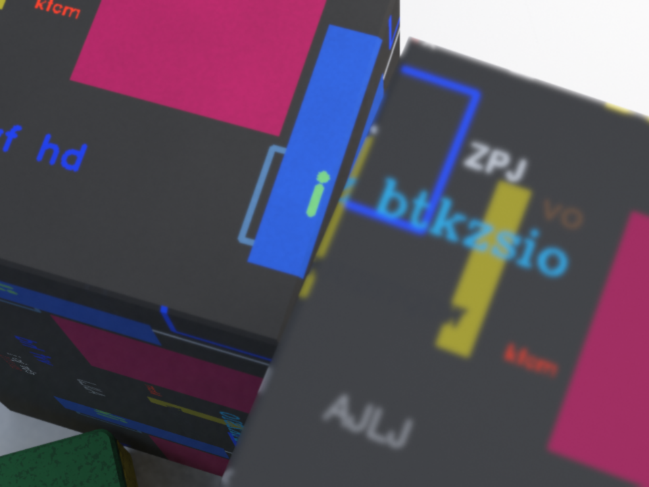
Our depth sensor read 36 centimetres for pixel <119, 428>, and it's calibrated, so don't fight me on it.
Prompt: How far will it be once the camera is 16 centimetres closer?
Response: Going by the figure you gave, it's 20 centimetres.

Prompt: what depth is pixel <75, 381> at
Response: The depth is 31.3 centimetres.

